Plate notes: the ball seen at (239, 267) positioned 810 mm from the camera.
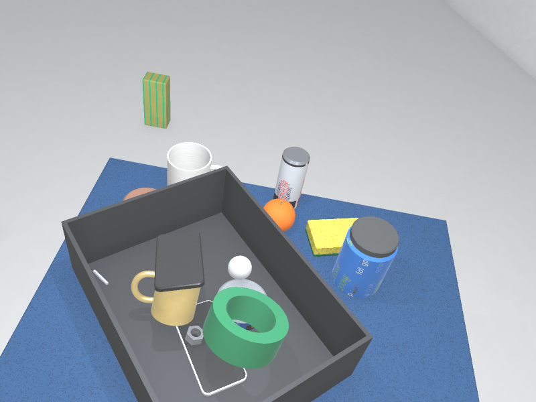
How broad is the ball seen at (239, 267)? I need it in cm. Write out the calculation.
Depth = 81.0 cm (from the question)
Endpoints: (228, 268), (251, 268)
Apparent size = 251 - 228 = 23 px
Focal length ≈ 490 px
Real size = depth × apparent size / focal length = 81.0 × 23 / 490 = 3.8 cm
